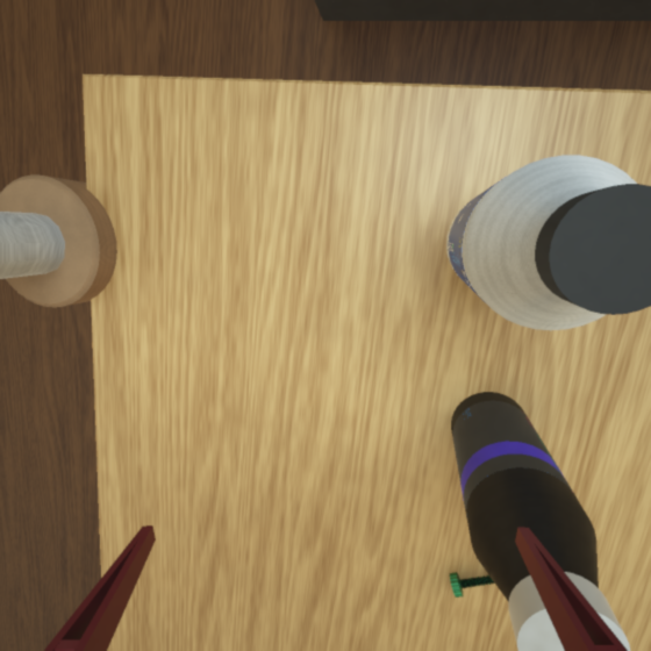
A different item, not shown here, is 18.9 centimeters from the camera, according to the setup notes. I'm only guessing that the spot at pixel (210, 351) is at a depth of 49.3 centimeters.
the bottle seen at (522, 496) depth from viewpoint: 15.8 centimeters
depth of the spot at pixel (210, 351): 29.5 centimeters
